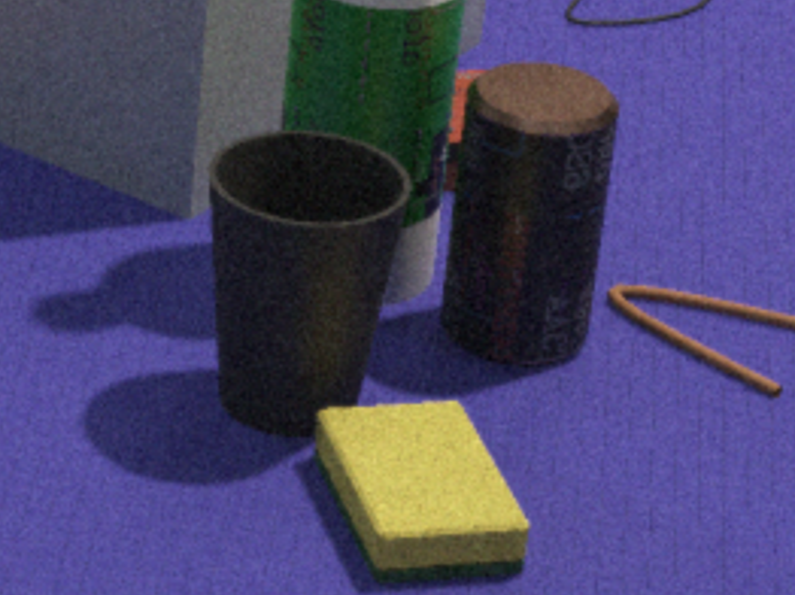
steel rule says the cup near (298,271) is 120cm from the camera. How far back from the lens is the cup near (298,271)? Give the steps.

Depth ≈ 120.0 cm, as given
So the depth is 120.0 cm.
